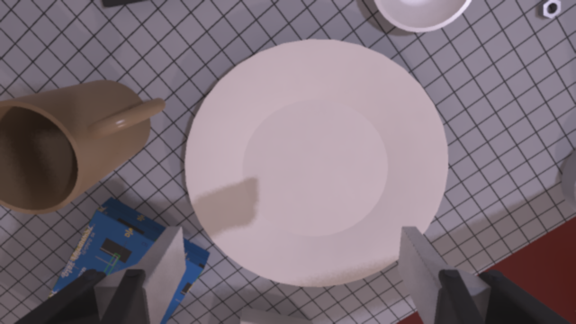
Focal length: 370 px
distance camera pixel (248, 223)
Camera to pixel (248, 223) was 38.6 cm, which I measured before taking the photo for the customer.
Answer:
38.6 cm
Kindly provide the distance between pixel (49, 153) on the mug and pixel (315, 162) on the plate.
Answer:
23.7 cm
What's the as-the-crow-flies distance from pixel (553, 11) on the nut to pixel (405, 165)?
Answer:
18 cm
